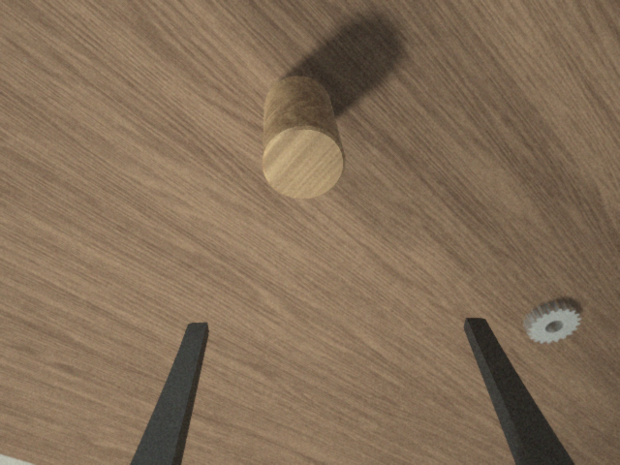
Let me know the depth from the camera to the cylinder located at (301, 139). 22.4 centimetres
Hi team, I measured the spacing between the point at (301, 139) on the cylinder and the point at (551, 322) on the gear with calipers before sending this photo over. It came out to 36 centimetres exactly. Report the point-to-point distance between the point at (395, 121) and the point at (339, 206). 7.9 centimetres
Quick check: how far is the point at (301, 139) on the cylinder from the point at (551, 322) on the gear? 36 centimetres
